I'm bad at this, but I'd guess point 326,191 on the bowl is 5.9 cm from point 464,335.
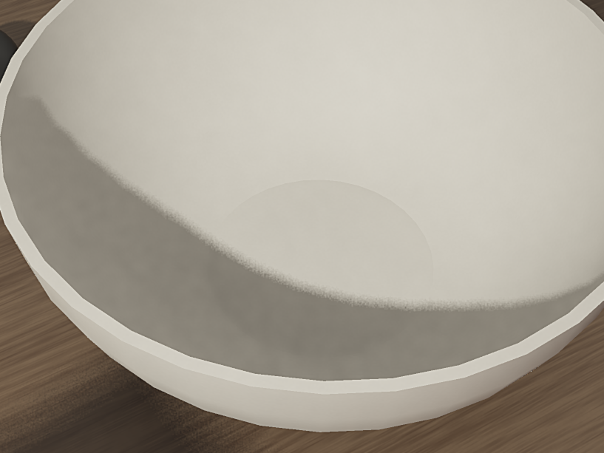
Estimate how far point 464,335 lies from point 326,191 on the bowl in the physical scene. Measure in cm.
6.7 cm
